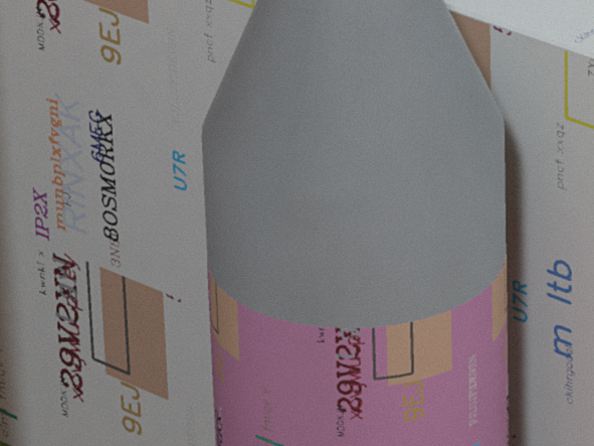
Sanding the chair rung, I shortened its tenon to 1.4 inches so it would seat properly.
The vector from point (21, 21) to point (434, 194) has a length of 8.1 inches.
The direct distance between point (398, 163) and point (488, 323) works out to 2.4 inches.
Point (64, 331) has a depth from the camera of 53.5 inches.
